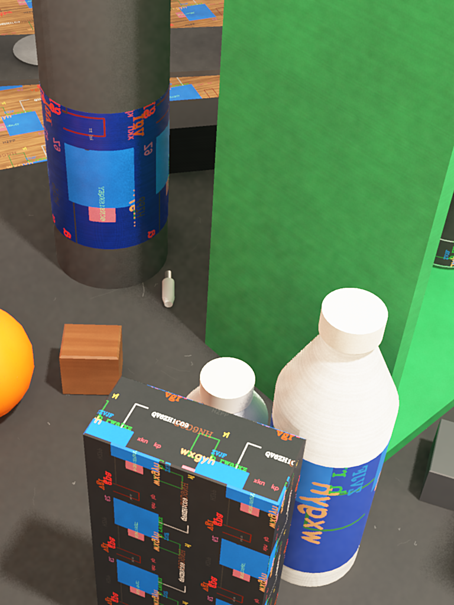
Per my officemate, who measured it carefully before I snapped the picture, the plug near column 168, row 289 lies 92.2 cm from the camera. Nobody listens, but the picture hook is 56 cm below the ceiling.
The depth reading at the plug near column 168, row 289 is 92.2 cm.
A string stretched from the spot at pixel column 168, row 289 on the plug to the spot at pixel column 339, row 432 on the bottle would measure 37.7 cm.
